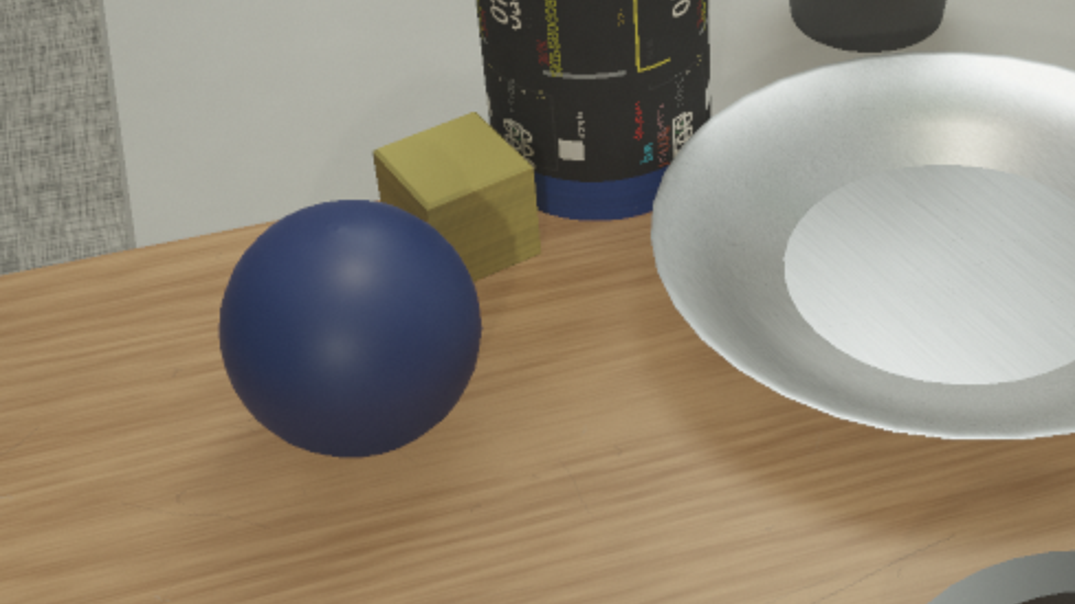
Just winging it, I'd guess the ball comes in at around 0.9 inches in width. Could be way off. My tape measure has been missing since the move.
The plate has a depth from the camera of 21.8 inches.
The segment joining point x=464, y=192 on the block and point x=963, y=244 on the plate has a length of 5.8 inches.
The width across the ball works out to 2.5 inches.
